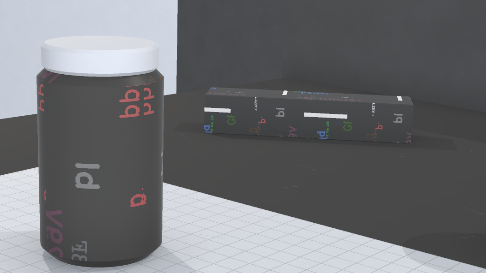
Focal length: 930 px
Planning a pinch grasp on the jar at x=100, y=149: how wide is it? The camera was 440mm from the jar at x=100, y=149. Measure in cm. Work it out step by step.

Distance from the camera = 44.0 cm, as given
Opposite edges: (38, 151), (162, 151)
Size in the image = 162 - 38 = 124 px
Real size = distance from the camera × size in the image / focal length = 44.0 × 124 / 930 = 5.9 cm
